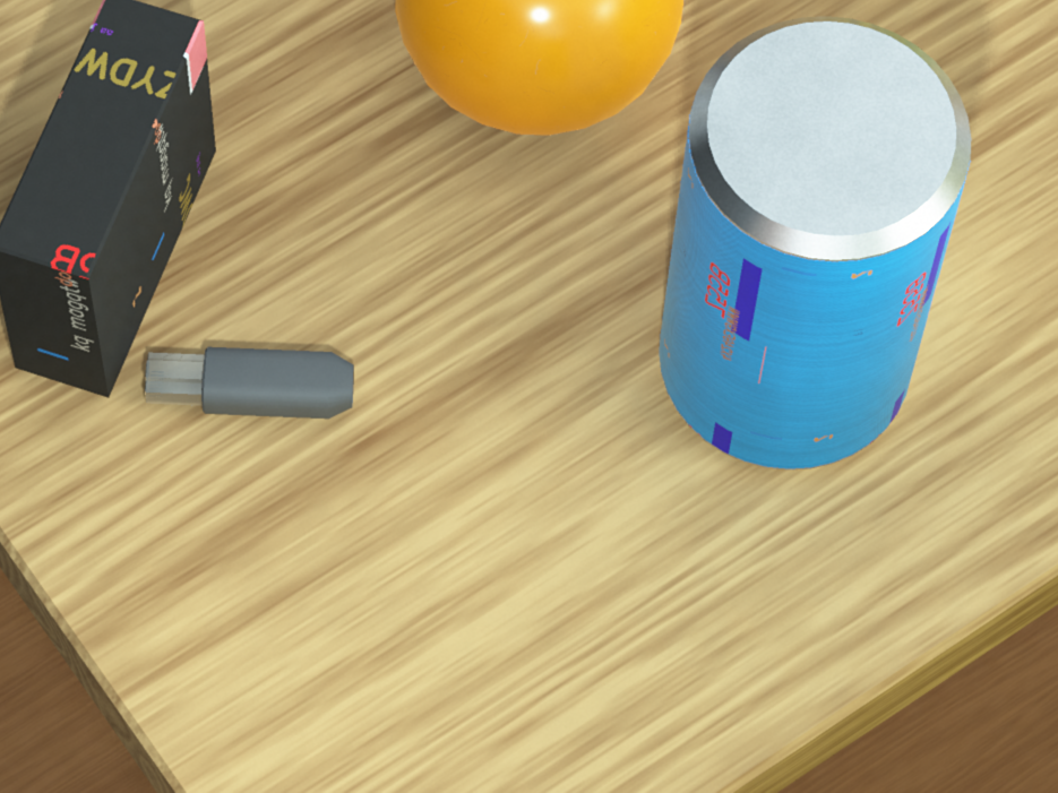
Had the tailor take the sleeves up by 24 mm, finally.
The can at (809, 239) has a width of 64 mm.
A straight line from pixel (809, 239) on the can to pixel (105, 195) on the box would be 181 mm long.
